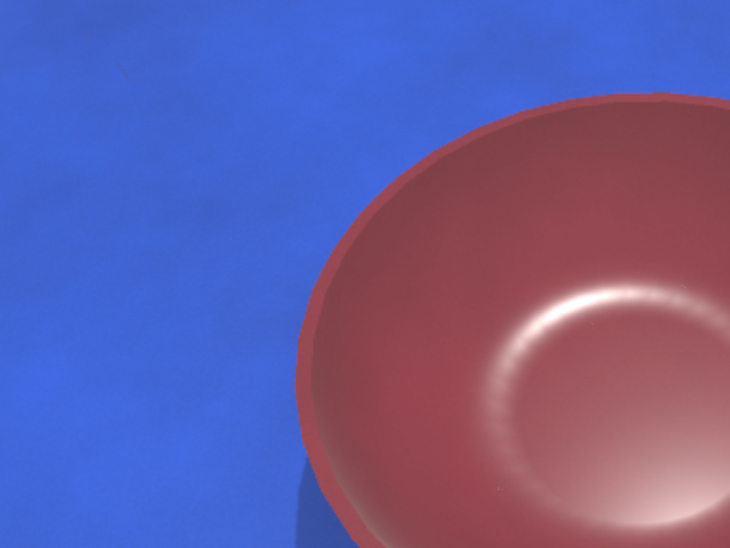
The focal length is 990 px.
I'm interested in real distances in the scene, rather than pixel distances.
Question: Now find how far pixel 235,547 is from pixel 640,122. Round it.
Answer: approx 0.13 m

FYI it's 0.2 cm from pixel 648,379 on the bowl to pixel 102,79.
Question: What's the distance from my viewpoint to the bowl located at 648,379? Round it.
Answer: 0.21 m, roughly.

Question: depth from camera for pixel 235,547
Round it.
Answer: Around 0.21 m.

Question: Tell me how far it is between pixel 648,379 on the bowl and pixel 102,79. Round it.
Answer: About 0.2 m, going by the photo. Is 0.2 cm a typo?

